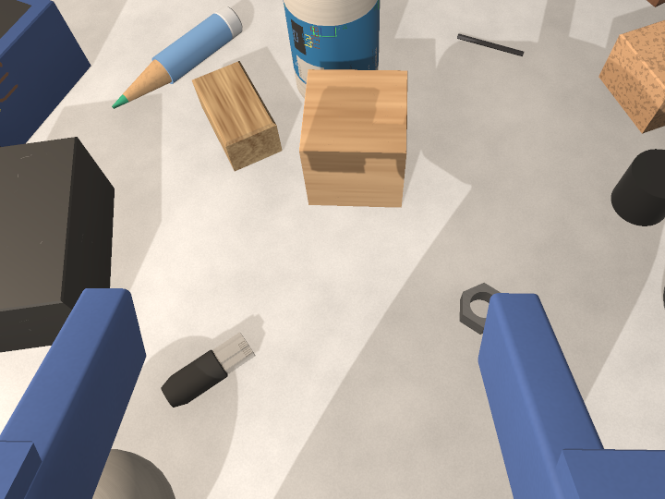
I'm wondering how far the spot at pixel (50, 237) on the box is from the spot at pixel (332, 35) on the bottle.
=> ~6.3 in
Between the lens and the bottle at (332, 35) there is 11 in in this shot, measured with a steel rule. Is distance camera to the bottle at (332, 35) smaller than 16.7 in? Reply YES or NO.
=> YES
